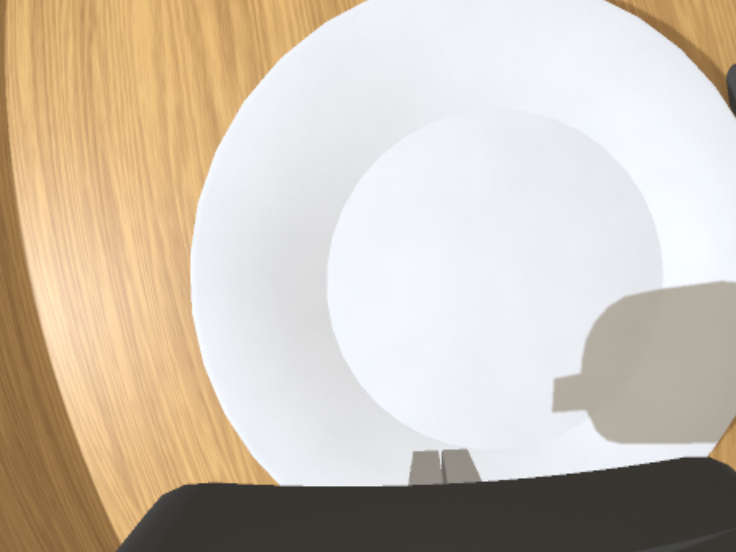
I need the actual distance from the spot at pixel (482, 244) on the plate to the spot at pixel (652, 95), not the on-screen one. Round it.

9 cm

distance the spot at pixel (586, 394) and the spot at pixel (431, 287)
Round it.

8 cm

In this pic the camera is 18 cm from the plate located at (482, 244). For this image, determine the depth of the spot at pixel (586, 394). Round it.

18 cm

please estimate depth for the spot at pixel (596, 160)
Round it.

17 cm

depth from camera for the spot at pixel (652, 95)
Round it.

16 cm

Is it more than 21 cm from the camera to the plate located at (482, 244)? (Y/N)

N

